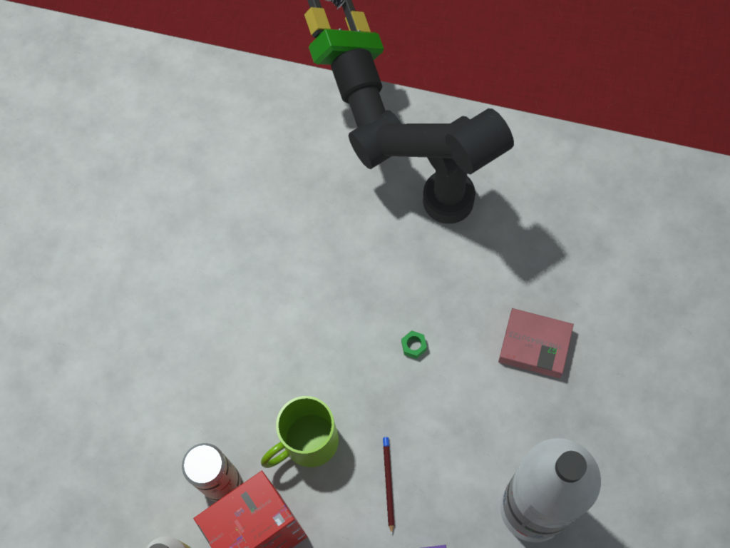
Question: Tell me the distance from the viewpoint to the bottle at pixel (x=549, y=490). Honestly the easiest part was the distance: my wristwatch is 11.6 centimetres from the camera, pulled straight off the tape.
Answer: Approximately 104.2 centimetres

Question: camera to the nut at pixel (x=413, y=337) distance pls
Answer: Approximately 137.5 centimetres

